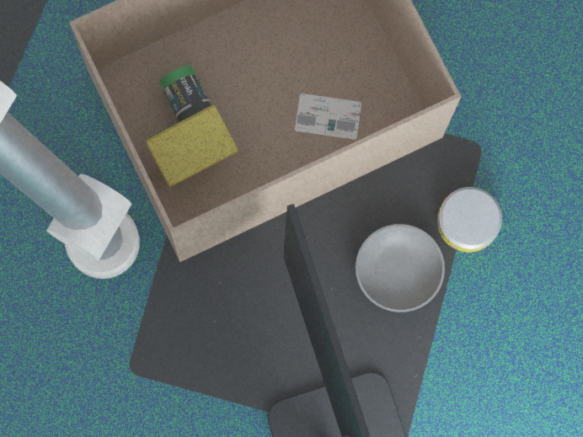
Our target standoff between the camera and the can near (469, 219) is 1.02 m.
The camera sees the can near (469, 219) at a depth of 2.24 m.
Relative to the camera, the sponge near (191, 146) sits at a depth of 2.2 m.
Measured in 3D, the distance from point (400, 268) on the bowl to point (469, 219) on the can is 0.11 m.
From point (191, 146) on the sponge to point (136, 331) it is 0.26 m.
